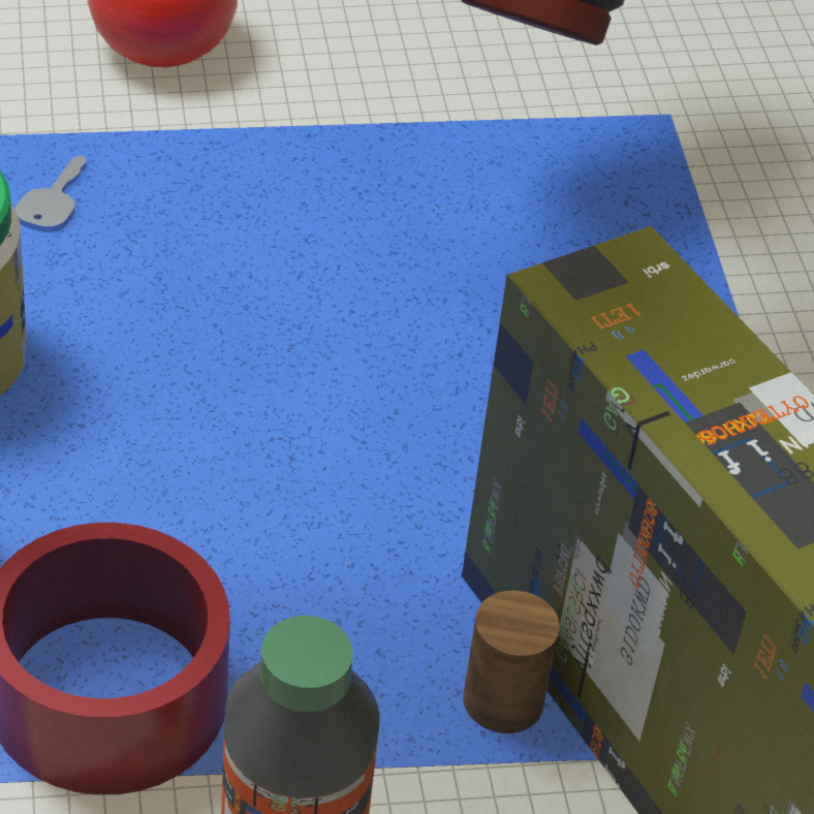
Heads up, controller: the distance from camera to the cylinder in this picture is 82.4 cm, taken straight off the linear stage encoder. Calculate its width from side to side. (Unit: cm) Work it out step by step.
Depth = 82.4 cm (as stated)
Edges: (469, 655), (551, 668)
Size in the image = √((551 - 469)² + (668 - 655)²) = 83 px
Focal length ≈ 2240 px
Real size = depth · size in the image / focal length = 82.4 · 83 / 2240 = 3.1 cm
